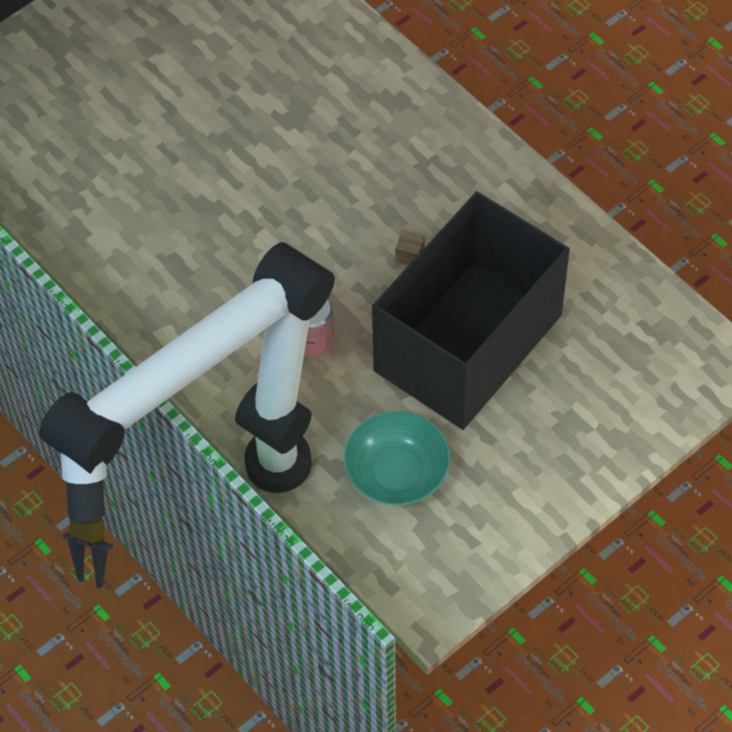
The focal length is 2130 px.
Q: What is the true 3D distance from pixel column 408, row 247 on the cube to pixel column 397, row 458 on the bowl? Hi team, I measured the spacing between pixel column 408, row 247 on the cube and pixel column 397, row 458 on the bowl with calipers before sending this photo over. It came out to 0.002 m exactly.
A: Roughly 0.42 m. The 0.002 m figure must have the wrong number or unit.
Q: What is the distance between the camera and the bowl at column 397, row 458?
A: ~3.72 m
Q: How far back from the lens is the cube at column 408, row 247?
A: ~3.9 m
